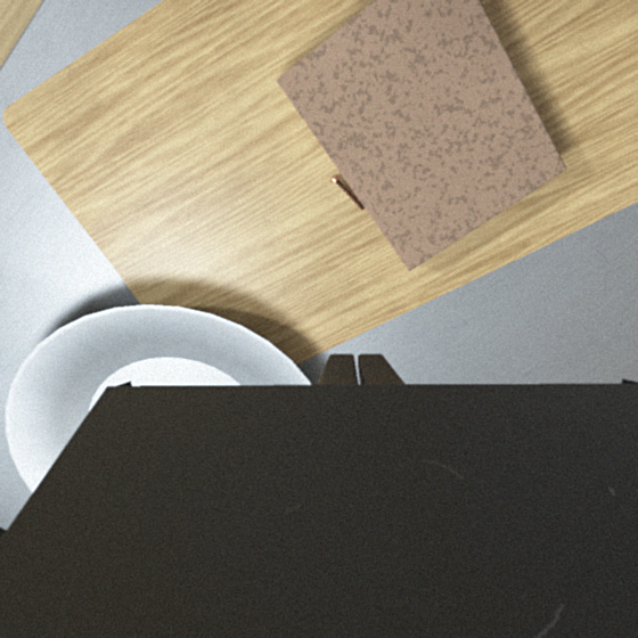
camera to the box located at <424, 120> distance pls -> about 29.4 cm
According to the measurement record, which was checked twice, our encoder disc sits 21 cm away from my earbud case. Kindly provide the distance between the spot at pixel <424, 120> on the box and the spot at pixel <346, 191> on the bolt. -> about 6.1 cm
